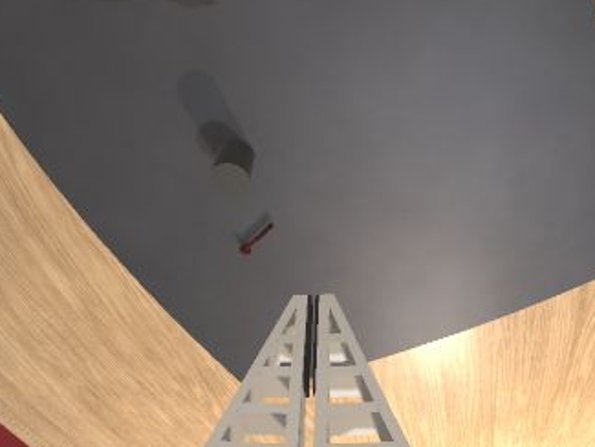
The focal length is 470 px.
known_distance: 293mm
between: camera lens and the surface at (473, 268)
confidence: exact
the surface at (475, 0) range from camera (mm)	191
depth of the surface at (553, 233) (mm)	274
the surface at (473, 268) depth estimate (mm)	293
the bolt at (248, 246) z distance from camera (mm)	281
